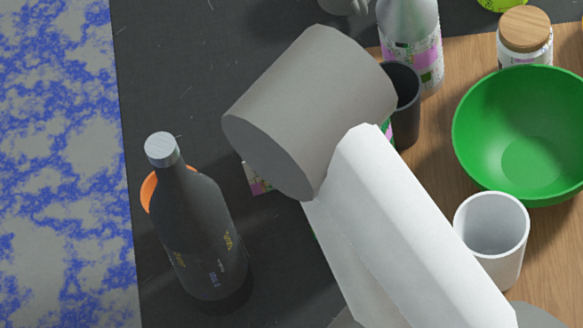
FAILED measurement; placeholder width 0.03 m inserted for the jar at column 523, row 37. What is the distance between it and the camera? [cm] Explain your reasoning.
True size: about 6.2 cm
Edges: (496, 38), (552, 35)
Size in pixels = sqrt((552 - 496)^2 + (38 - 35)^2) = 56 px
Focal length: about 1490 px
Depth = focal length * true size / size in pixels = 1490 * 6.2 / 56 = 165.0 cm
